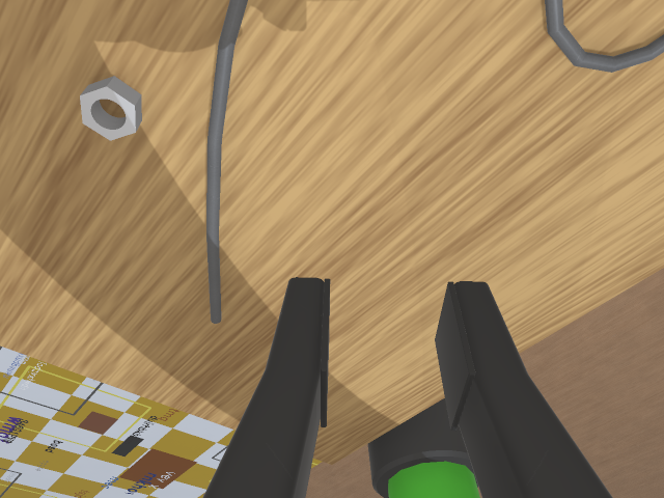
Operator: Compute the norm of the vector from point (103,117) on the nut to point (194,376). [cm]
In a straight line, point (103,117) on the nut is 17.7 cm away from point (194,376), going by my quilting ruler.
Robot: 17.7 cm
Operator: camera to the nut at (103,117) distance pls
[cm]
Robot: 19.1 cm
